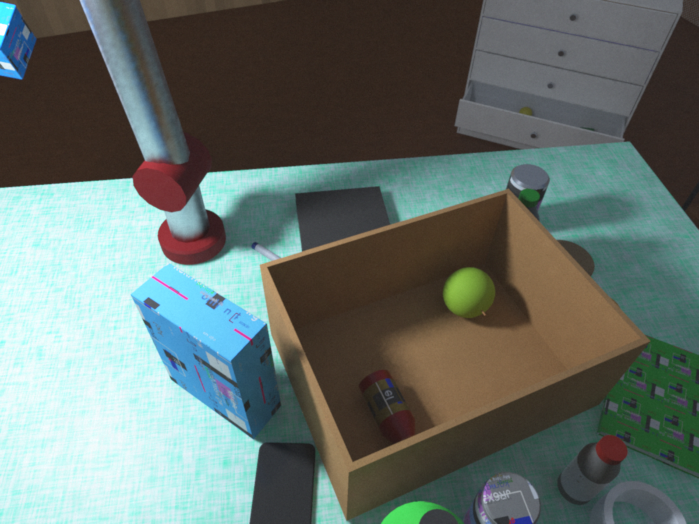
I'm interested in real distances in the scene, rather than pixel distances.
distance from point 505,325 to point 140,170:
61 centimetres
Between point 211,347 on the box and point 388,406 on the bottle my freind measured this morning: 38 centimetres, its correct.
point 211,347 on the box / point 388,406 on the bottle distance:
38 centimetres
